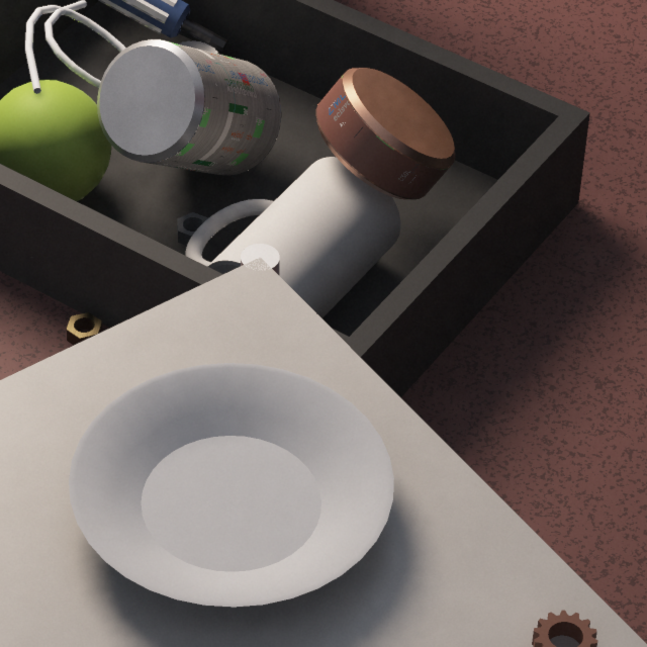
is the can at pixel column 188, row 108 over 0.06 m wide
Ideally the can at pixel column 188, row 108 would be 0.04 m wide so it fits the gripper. yep
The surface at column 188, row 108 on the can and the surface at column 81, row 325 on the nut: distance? 0.14 m
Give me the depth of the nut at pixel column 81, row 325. 1.67 m
